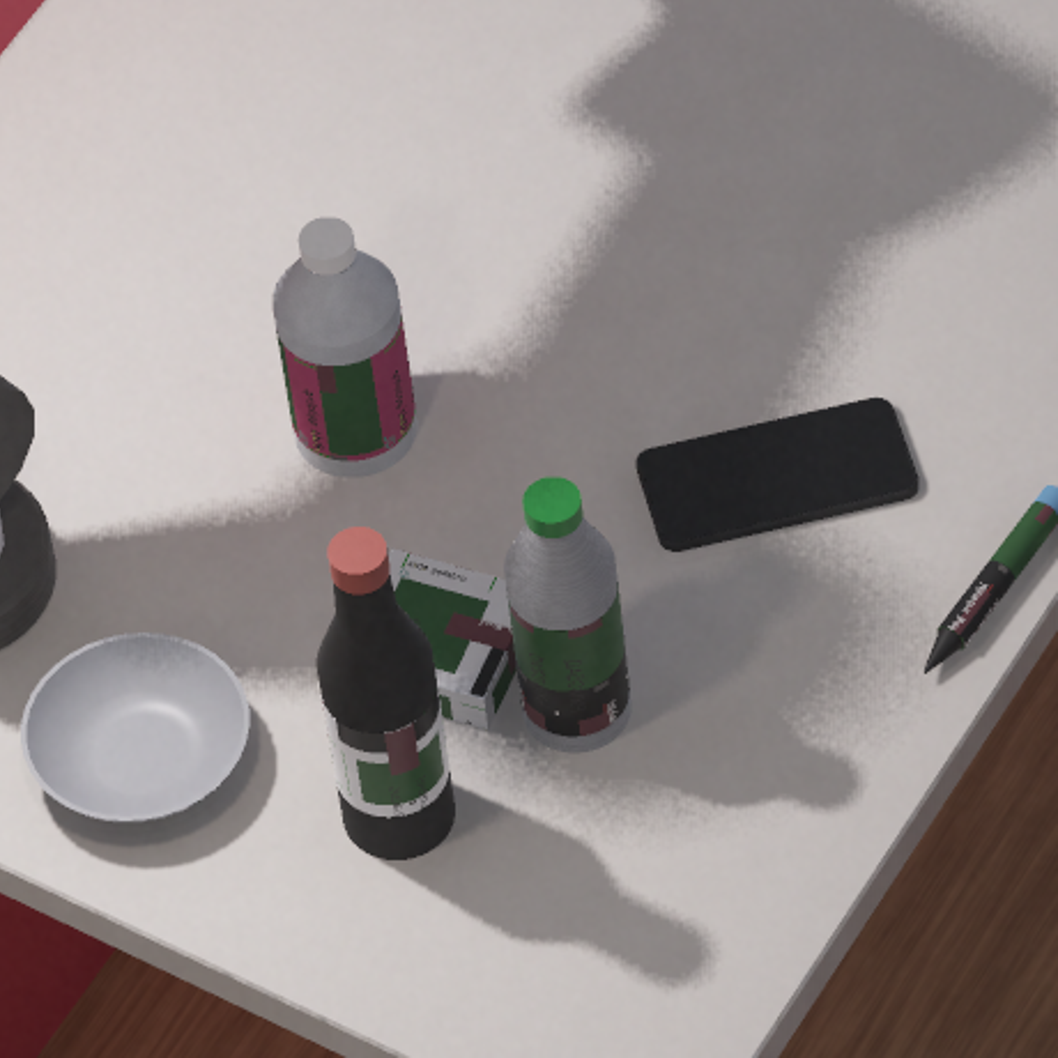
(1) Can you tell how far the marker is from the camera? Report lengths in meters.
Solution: 3.42 m.
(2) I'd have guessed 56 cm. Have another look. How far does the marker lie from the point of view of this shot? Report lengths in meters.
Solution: 3.42 m.
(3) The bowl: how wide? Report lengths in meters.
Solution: 0.12 m.
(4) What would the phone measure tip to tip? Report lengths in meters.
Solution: 0.14 m.
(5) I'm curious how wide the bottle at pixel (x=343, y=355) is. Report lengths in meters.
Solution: 0.07 m.
